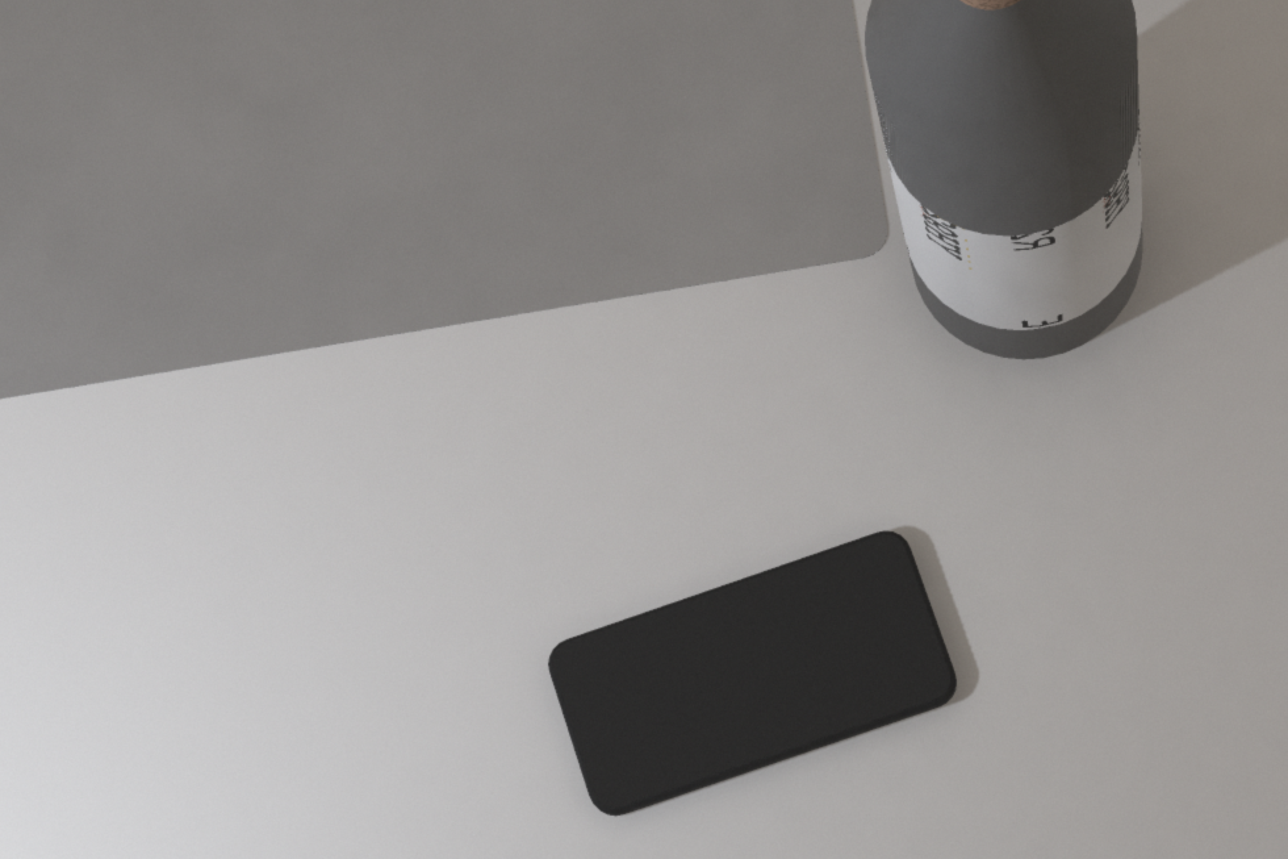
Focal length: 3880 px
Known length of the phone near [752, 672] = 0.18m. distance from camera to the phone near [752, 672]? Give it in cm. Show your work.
Actual span = 18.0 cm, as given
Opposite edges: (571, 735), (932, 611)
Span in the image = √((932 − 571)² + (735 − 611)²) = 382 px
Depth = focal length × actual span ÷ span in the image = 3880 × 18.0 ÷ 382 = 182.8 cm
